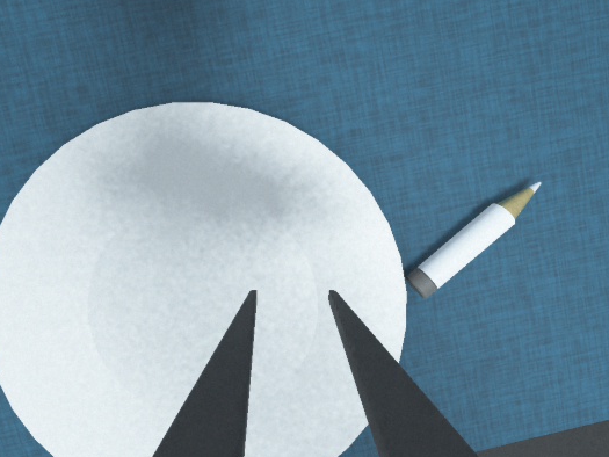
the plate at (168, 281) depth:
23.6 centimeters
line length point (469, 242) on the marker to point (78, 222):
24.6 centimeters
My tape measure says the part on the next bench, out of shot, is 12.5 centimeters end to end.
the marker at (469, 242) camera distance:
24 centimeters
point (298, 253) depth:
24.3 centimeters
